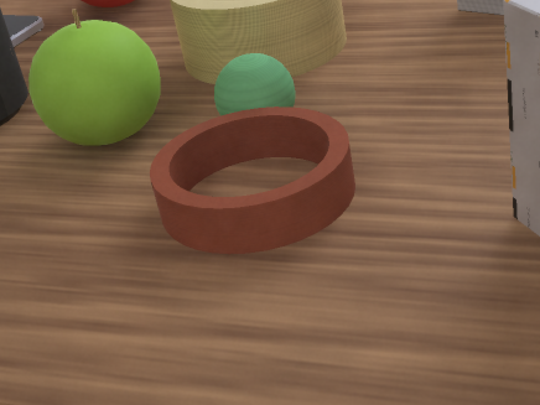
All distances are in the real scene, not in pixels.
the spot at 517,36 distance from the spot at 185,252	172 millimeters
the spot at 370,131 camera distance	507 millimeters
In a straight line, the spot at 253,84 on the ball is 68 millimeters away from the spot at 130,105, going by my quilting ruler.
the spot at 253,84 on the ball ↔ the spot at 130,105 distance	68 millimeters
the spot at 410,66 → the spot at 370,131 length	79 millimeters
